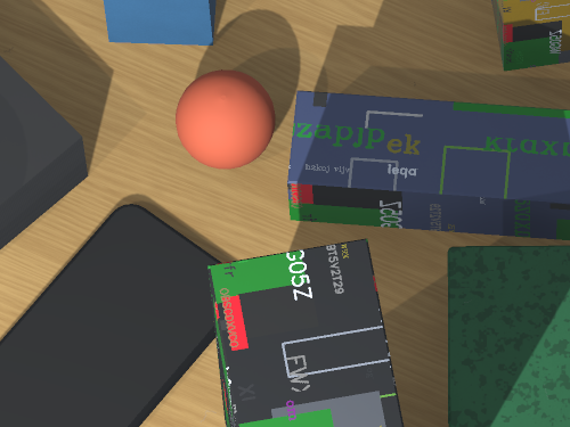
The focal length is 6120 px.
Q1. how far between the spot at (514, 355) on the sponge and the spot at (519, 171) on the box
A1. 0.3 feet

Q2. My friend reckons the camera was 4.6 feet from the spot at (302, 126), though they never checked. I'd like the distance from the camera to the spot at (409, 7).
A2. 8.7 feet

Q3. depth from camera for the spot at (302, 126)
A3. 8.5 feet

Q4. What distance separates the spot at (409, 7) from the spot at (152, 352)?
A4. 0.7 feet

